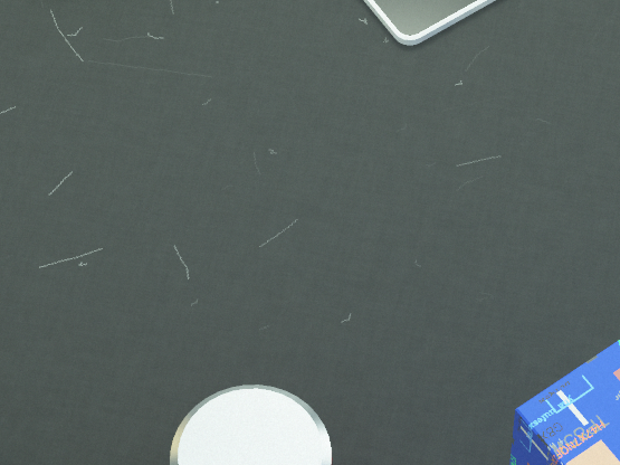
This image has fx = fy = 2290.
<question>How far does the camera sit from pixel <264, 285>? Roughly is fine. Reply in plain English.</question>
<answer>Relative to the camera, pixel <264, 285> sits at a depth of 1.21 m.</answer>
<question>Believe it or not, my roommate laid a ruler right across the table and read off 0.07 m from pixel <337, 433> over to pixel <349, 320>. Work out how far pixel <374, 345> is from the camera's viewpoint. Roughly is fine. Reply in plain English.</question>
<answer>The depth of pixel <374, 345> is 1.27 m.</answer>
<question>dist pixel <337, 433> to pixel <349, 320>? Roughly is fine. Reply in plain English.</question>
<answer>Taking depth into account, pixel <337, 433> and pixel <349, 320> are 0.07 m apart.</answer>
